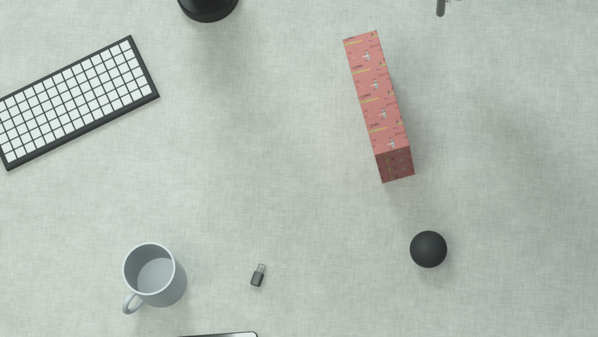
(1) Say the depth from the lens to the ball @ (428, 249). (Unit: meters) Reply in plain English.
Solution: I'd estimate 2.59 metres.
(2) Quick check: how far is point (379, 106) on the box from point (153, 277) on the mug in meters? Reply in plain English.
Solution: Approximately 0.5 metres.
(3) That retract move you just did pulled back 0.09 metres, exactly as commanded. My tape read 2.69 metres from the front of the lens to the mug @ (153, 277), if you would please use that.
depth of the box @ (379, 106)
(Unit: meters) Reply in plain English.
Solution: Depth: 2.55 metres.
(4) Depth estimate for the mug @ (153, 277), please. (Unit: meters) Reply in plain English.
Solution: That's 2.69 metres.
